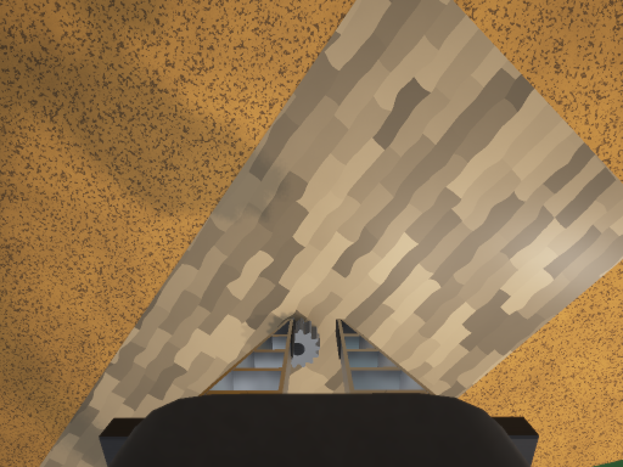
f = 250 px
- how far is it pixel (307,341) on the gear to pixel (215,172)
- approx. 16.2 centimeters
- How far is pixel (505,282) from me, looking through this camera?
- approx. 22.4 centimeters
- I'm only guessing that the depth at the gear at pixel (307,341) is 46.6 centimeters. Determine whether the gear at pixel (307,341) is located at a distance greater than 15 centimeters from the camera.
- yep
